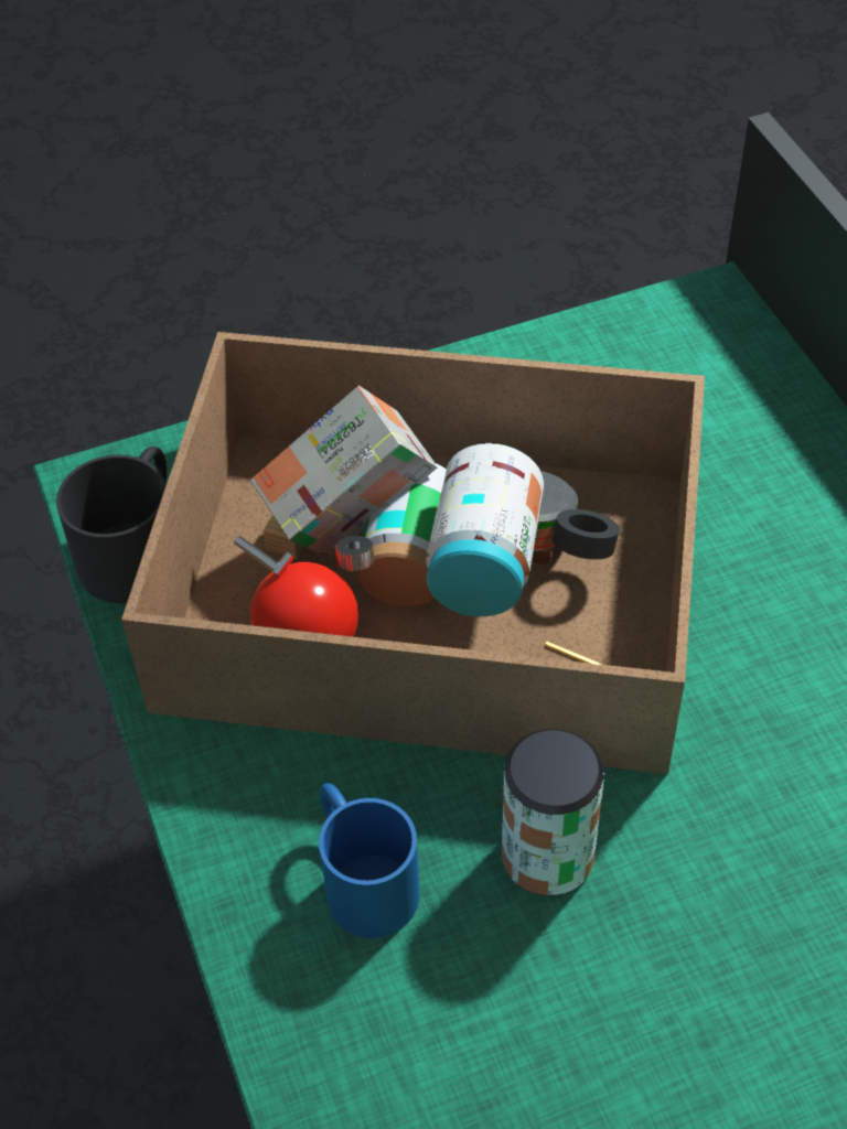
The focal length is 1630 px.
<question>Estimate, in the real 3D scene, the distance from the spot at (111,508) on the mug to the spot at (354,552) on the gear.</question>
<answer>24 centimetres</answer>
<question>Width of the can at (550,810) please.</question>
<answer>6 centimetres</answer>
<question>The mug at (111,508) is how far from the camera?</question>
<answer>136 centimetres</answer>
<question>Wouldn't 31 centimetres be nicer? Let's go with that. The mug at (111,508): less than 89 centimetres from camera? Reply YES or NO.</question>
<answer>NO</answer>
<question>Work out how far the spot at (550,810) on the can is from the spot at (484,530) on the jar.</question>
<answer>22 centimetres</answer>
